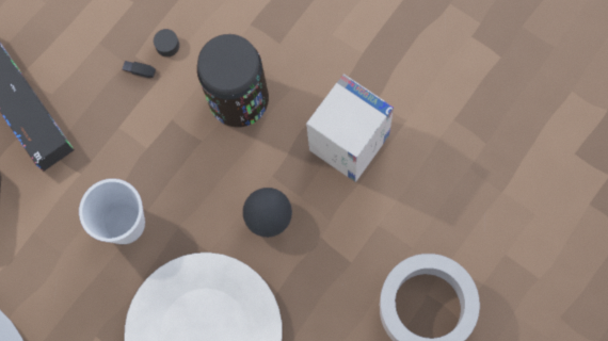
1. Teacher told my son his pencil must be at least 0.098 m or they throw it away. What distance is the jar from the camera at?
1.21 m
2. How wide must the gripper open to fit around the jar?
0.07 m
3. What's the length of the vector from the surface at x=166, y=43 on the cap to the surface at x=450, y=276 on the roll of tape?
0.43 m
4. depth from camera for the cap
1.35 m
